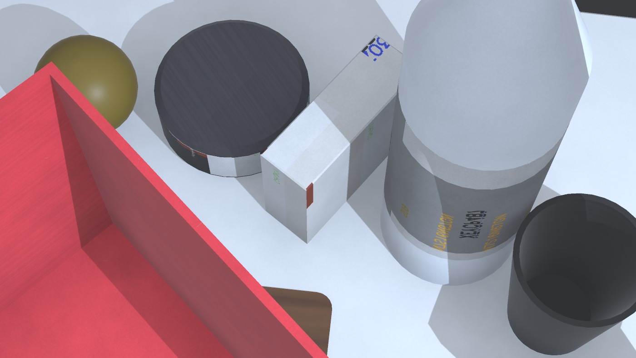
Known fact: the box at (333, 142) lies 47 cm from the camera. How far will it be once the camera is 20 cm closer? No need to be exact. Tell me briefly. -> That comes to 27 cm.
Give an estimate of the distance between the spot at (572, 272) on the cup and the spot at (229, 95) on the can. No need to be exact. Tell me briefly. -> 17 cm
